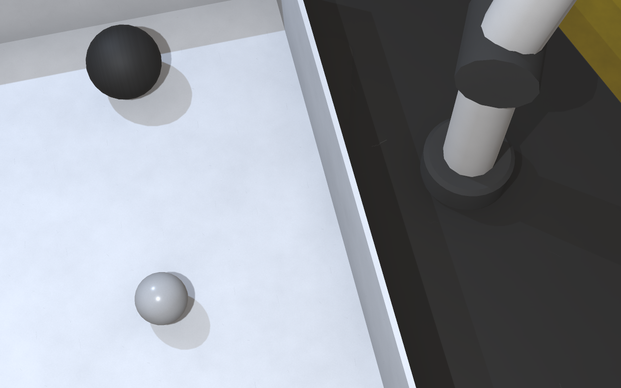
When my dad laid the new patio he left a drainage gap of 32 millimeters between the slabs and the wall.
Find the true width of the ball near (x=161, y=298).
roughly 42 millimeters
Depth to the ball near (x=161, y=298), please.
roughly 788 millimeters
